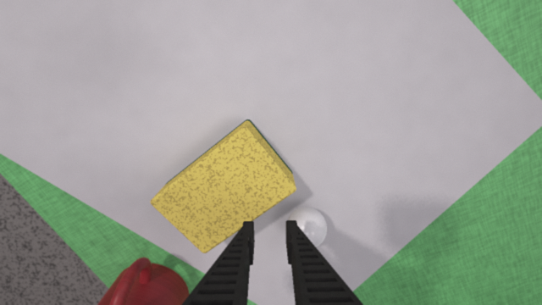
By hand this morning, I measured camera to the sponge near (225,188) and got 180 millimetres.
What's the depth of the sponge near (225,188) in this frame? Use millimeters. 180 millimetres.
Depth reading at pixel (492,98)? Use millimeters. Depth: 196 millimetres.
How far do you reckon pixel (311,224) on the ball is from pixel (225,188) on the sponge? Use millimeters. It comes to 73 millimetres.
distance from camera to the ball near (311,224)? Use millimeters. That's 195 millimetres.
